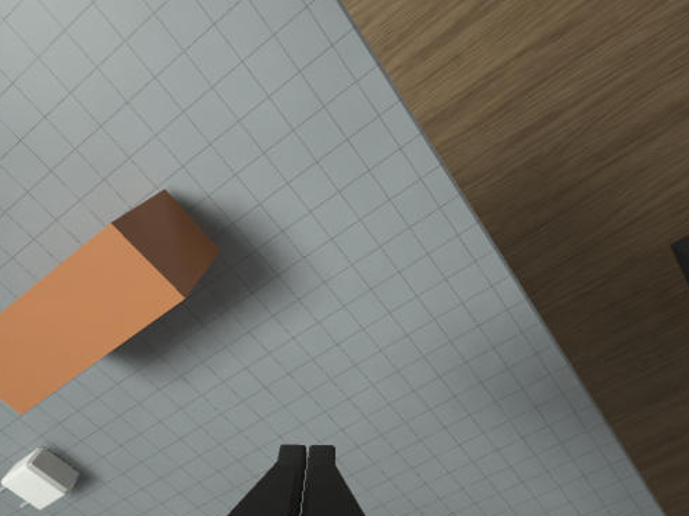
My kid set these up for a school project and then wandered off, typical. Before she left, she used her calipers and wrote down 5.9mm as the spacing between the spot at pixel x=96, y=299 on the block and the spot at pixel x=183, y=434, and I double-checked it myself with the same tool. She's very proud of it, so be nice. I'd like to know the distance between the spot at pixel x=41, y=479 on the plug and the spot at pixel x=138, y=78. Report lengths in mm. 267mm
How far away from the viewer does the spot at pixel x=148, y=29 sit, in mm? 195mm
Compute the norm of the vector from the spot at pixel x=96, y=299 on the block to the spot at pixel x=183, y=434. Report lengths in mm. It looks closer to 145mm, so I'd double-check that 5.9mm.
